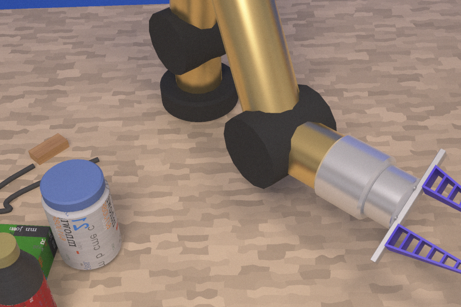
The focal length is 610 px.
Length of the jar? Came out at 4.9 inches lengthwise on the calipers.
Along its longest axis, the jar measures 4.9 inches.

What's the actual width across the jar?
The width across the jar works out to 2.6 inches.

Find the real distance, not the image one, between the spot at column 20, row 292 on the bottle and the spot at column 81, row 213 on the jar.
In the real scene, the spot at column 20, row 292 on the bottle and the spot at column 81, row 213 on the jar are separated by 4 inches, point to point.

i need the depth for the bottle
Relative to the camera, the bottle sits at a depth of 21.7 inches.

